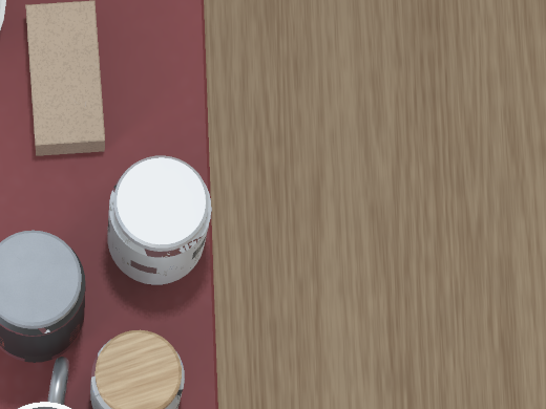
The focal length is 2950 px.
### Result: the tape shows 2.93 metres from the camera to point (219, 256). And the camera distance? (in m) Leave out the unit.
2.93

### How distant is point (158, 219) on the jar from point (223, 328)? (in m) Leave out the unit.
1.01

